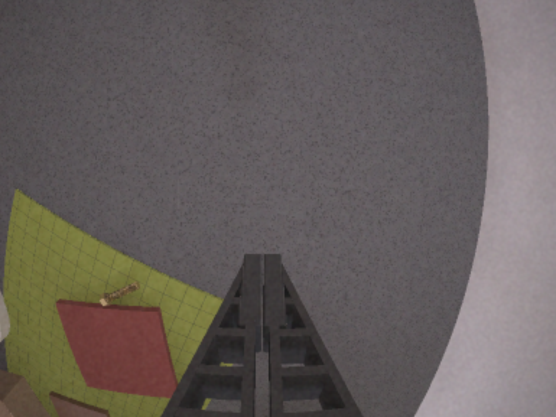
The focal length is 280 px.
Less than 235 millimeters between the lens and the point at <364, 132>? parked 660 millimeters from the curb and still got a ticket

yes

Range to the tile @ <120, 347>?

179 millimeters

